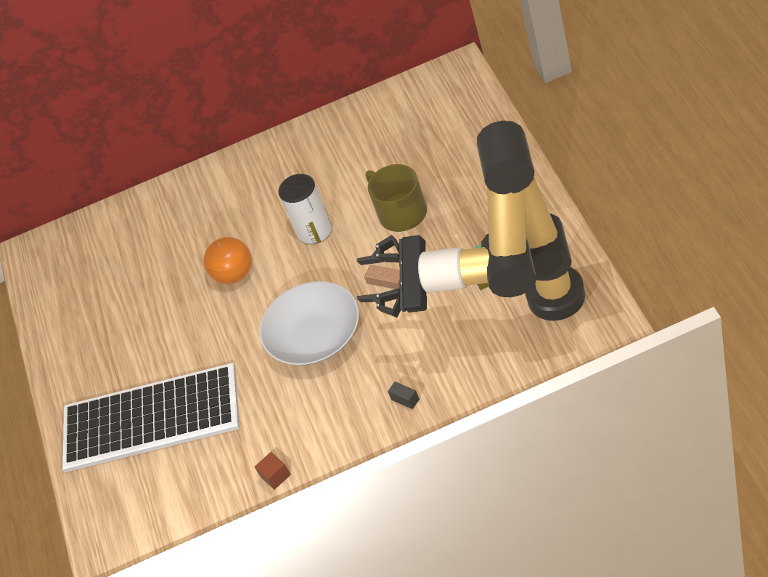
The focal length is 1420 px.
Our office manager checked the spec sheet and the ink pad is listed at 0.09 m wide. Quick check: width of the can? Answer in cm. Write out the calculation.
Depth ≈ 247.7 cm
Endpoints: (288, 216), (322, 201)
Size in pixels = √((322 − 288)² + (216 − 201)²) = 37 px
True size = depth × size in pixels / focal length = 247.7 × 37 / 1420 = 6.5 cm
